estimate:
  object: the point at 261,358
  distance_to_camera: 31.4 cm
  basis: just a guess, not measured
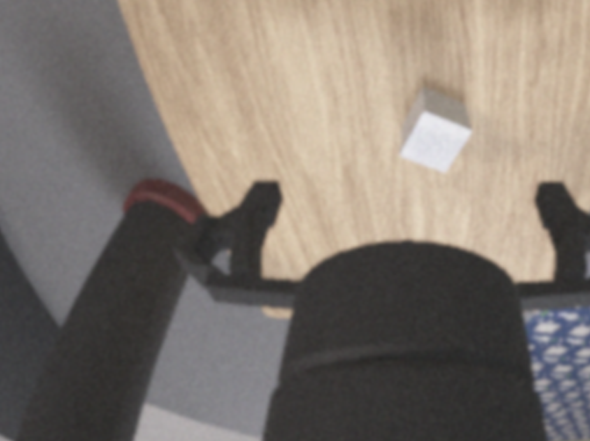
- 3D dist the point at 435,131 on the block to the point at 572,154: 11.6 cm
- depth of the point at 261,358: 59.2 cm
